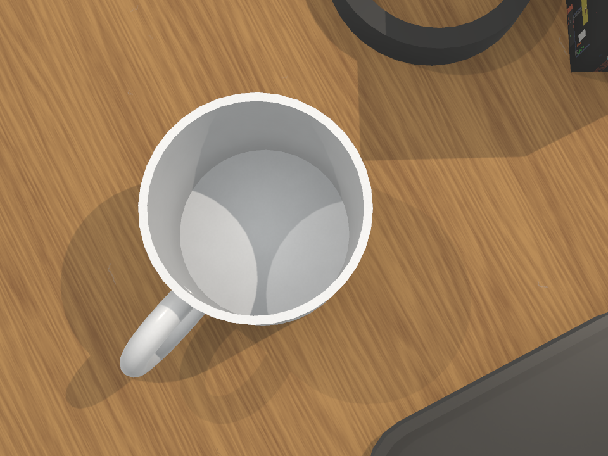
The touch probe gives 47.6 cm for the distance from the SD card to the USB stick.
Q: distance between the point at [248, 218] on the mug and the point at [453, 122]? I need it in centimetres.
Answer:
10.1
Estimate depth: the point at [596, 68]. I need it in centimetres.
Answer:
38.1
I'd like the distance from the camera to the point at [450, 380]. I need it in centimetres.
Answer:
37.1
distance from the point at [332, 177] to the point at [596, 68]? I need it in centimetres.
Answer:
12.8
